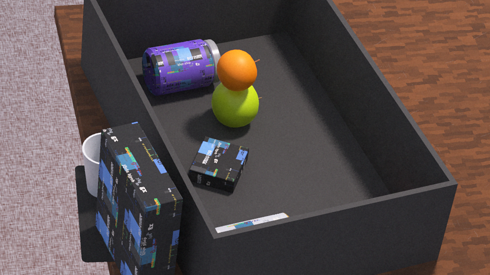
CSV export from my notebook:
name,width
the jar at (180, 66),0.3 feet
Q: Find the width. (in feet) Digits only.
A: 0.3
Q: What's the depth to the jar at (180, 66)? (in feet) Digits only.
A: 10
